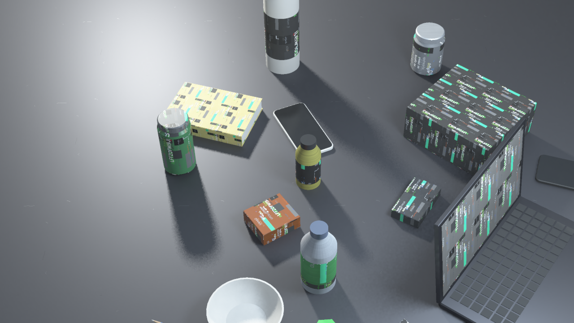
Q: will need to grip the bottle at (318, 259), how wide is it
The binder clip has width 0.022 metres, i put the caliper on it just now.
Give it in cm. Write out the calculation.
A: Depth ≈ 133.4 cm
Endpoints: (300, 257), (336, 257)
Apparent span = 336 − 300 = 36 px
Focal length ≈ 810 px
Real span = depth × apparent span / focal length = 133.4 × 36 / 810 = 5.9 cm
